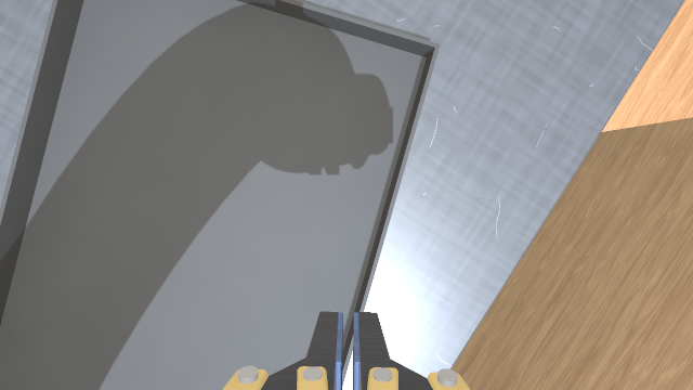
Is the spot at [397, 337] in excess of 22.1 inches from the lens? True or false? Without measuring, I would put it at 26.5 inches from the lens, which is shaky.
False.
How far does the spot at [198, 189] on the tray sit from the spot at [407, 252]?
About 5.8 inches.
